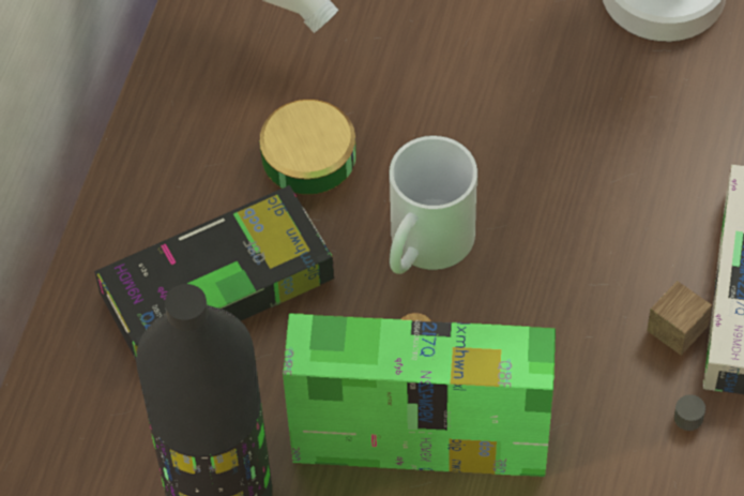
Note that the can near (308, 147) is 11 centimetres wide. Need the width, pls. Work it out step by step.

True size ≈ 11.0 cm (from the question)
There's nothing to calculate: the width is 11.0 cm.
